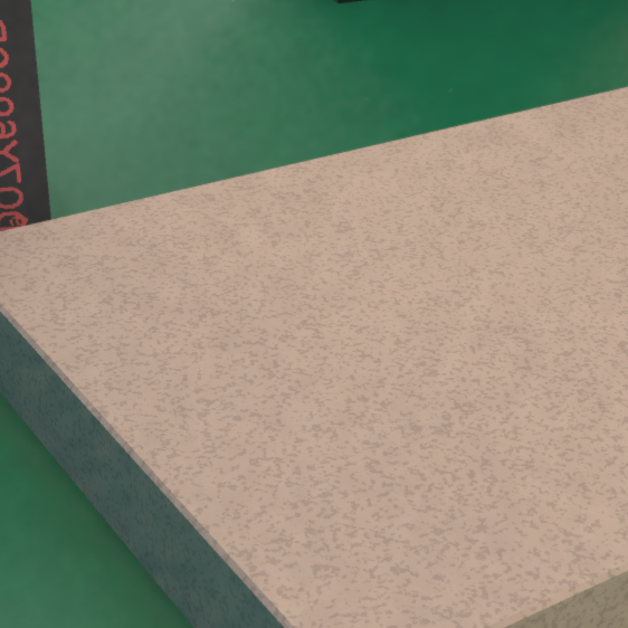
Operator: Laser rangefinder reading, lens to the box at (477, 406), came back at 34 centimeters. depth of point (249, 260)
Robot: 40.4 centimeters
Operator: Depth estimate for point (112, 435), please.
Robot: 33 centimeters
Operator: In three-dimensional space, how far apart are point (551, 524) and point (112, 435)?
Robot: 10.2 centimeters
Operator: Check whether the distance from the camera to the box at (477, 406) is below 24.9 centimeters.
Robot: no
